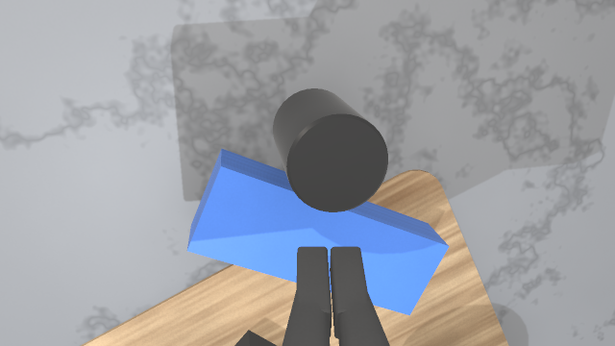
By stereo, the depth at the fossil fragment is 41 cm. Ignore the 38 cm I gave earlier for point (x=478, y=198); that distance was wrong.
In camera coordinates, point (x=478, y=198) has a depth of 20.4 cm.
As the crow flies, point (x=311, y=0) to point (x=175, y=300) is 13.3 cm.
